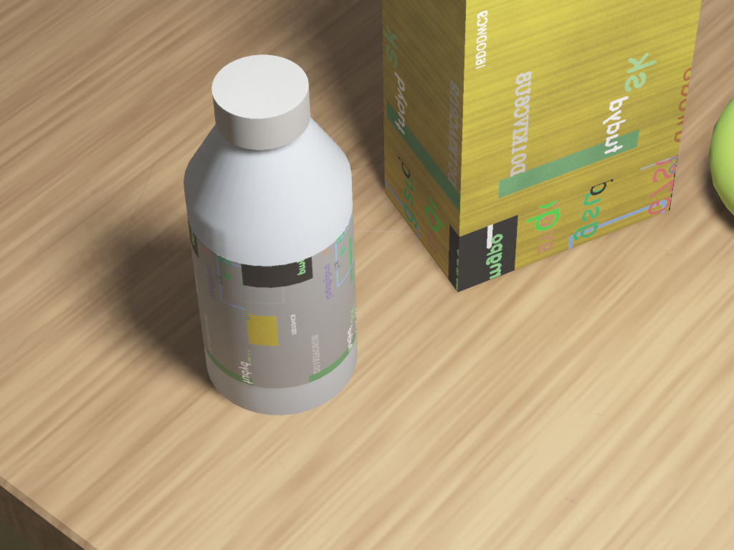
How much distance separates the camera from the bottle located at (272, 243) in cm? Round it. 57
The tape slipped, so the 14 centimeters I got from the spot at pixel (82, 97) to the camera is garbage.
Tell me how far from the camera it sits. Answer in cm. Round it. 75
